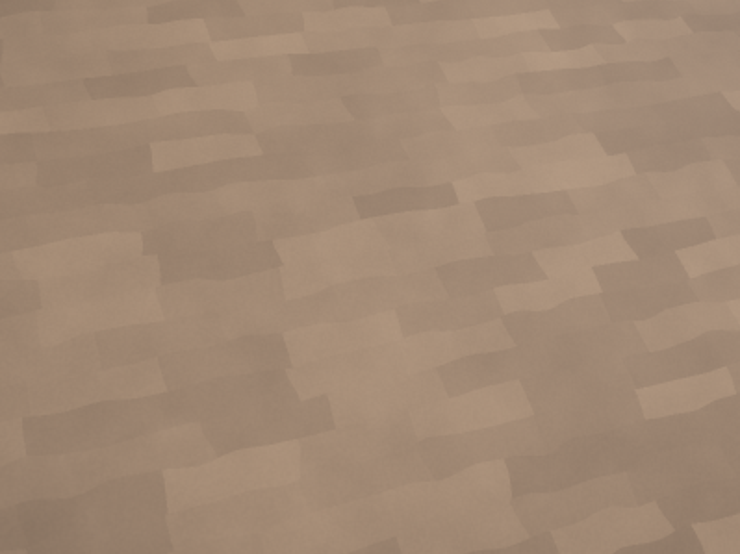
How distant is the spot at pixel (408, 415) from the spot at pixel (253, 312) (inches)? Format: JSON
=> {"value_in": 1.8}
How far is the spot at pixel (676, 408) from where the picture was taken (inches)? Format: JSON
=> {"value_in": 8.1}
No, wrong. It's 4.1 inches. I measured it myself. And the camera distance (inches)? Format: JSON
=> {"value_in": 4.1}
